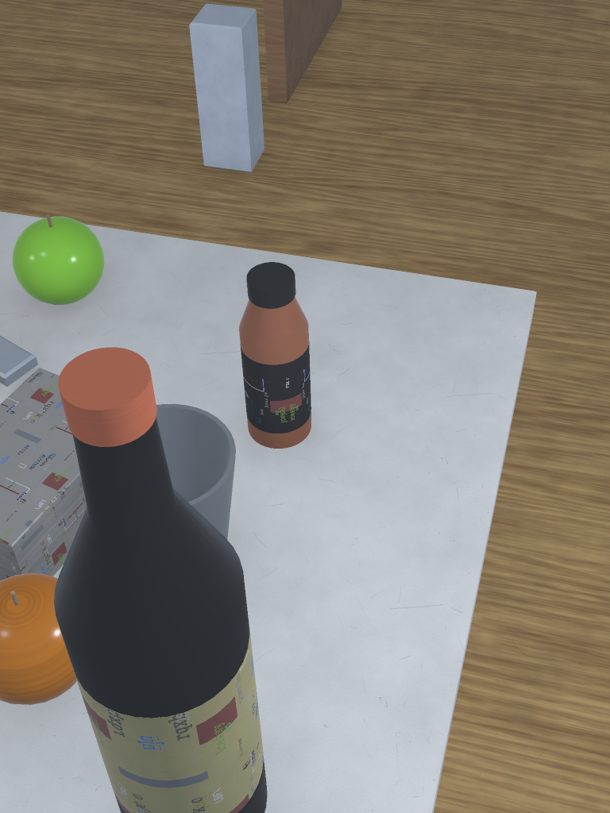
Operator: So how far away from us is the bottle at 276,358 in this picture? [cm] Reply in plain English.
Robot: 67.7 cm, roughly.
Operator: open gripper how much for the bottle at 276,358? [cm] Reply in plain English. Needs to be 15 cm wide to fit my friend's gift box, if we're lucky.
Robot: Approximately 4.3 cm.
